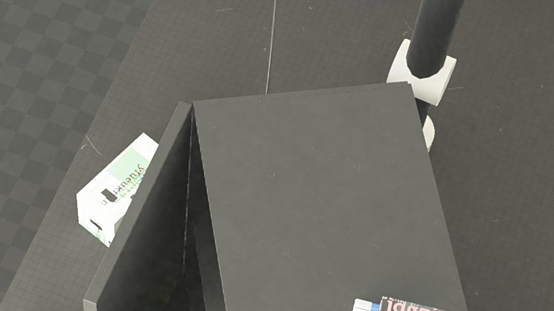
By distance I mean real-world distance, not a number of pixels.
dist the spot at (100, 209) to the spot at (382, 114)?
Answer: About 0.44m.
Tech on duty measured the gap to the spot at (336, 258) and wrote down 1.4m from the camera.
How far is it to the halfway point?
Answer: 0.7m.
